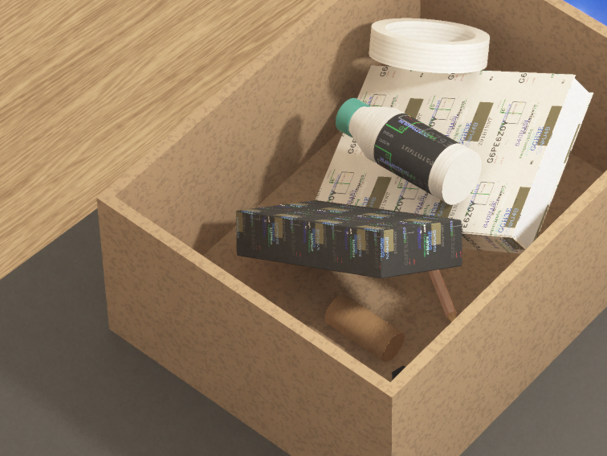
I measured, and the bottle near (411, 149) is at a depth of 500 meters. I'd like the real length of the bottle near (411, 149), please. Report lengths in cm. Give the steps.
500 meters can't be right, so I'll go by the picture.
Depth ≈ 272.1 cm
Endpoints: (339, 109), (474, 185)
Apparent size = √((474 - 339)² + (185 - 109)²) = 155 px
Focal length ≈ 3360 px
Actual size = depth · apparent size / focal length = 272.1 · 155 / 3360 = 12.6 cm
